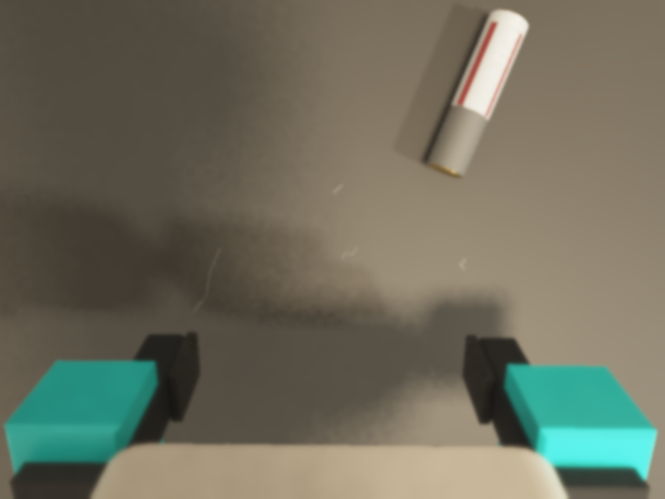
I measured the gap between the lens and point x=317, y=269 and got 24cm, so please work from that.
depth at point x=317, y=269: 24cm.
